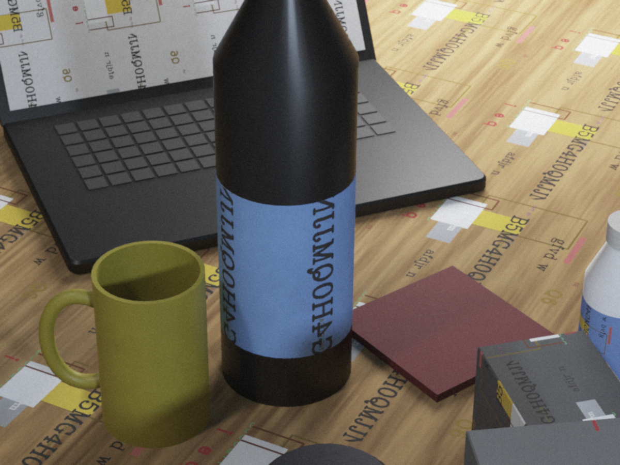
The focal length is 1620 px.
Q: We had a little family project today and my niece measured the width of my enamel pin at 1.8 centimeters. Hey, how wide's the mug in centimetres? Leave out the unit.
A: 10.6
